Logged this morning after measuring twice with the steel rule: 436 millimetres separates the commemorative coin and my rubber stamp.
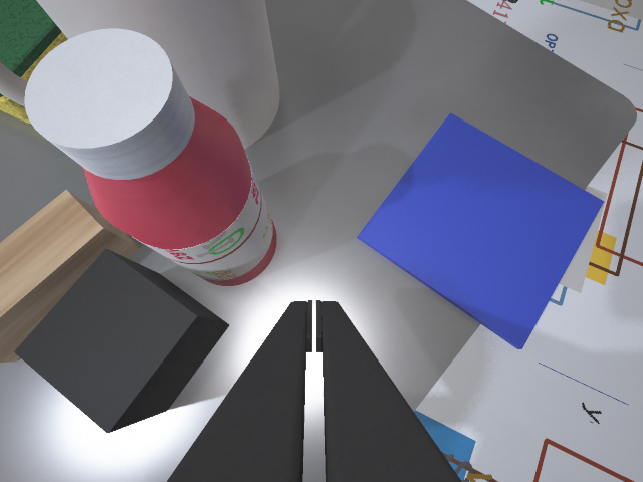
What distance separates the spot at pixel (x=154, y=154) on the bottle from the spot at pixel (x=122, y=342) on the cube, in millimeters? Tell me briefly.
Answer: Roughly 75 millimetres in a straight line.
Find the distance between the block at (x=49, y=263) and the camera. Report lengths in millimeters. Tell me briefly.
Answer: It's about 140 millimetres away.
